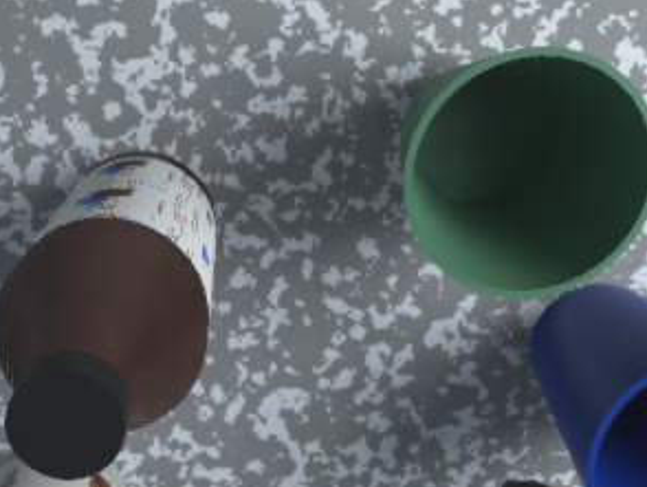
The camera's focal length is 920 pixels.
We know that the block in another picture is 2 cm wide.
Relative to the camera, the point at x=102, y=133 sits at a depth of 39 cm.
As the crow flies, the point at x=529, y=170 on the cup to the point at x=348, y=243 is 8 cm.
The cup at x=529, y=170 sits 41 cm from the camera.
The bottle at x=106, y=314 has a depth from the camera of 25 cm.
